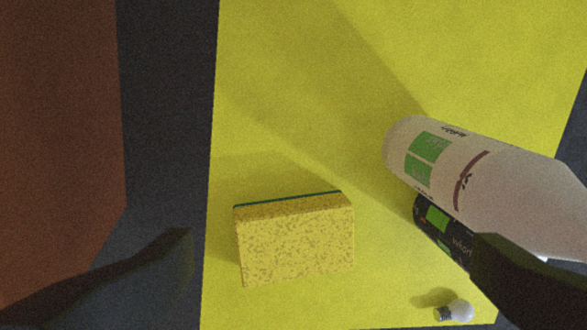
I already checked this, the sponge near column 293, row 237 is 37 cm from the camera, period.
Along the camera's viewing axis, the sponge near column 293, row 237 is 37 cm out.
